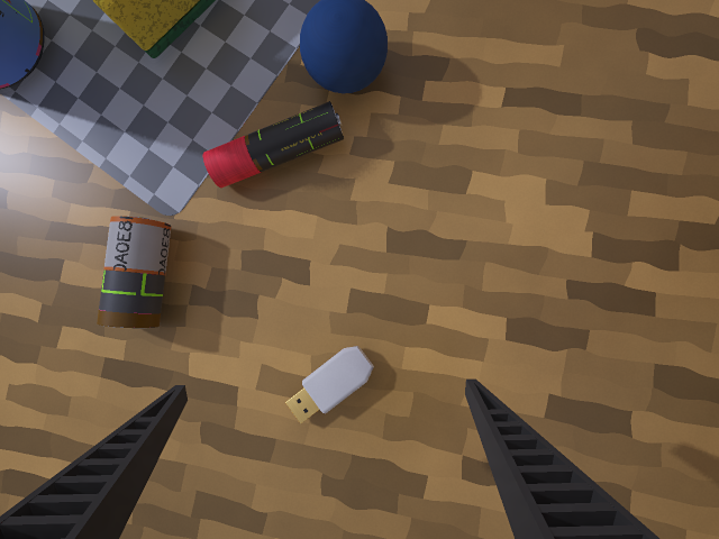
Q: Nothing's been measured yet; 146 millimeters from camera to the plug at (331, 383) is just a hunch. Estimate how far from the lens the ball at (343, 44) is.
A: I'd estimate 172 millimeters.
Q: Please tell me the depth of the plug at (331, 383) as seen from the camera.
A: The depth is 189 millimeters.
